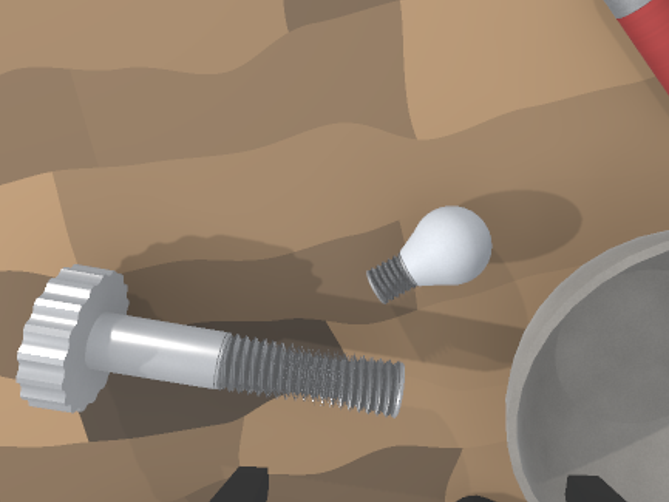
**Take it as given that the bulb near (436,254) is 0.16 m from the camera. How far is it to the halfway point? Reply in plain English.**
That comes to 0.08 m.

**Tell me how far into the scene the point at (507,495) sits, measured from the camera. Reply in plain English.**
0.21 m from the camera.

